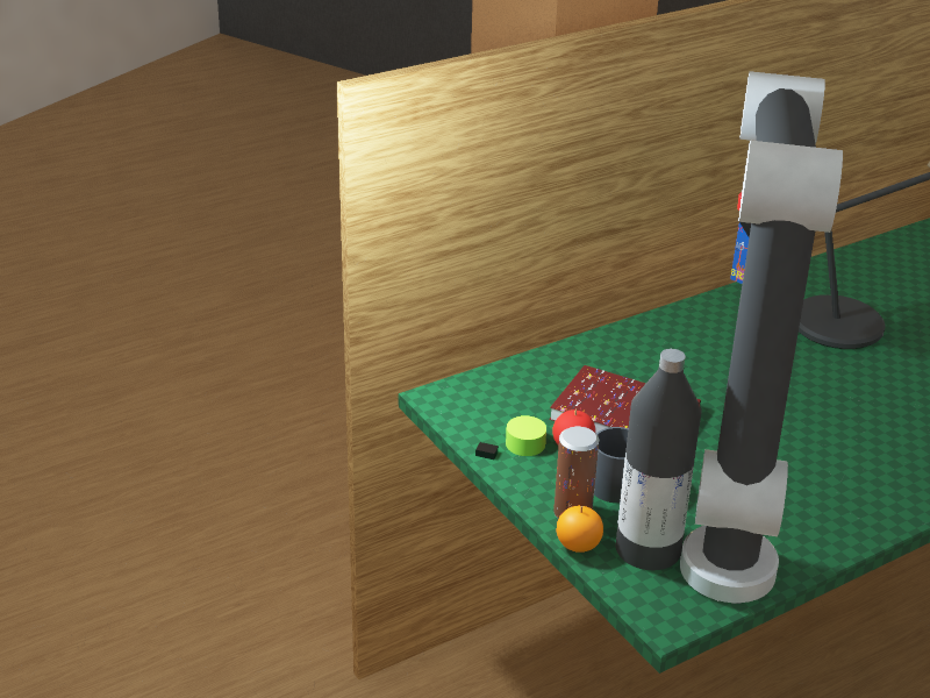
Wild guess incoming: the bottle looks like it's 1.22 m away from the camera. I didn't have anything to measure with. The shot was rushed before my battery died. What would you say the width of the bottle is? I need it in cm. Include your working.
Distance ≈ 174.7 cm
Opposite edges: (626, 454), (693, 464)
Span in the image = √((693 - 626)² + (464 - 454)²) = 68 px
Focal length ≈ 1380 px
Real span = distance × span in the image / focal length = 174.7 × 68 / 1380 = 8.6 cm
